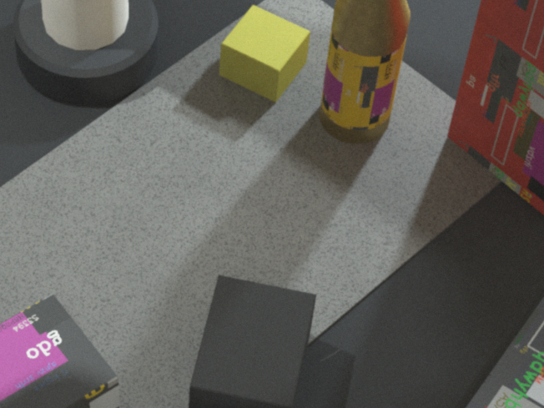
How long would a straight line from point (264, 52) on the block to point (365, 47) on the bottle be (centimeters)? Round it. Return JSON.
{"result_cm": 10}
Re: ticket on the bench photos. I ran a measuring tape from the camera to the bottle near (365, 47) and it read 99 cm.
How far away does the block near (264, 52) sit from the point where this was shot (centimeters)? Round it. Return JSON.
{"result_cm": 107}
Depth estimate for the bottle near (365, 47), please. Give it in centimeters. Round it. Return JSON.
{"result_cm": 99}
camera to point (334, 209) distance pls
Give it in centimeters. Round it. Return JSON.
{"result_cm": 104}
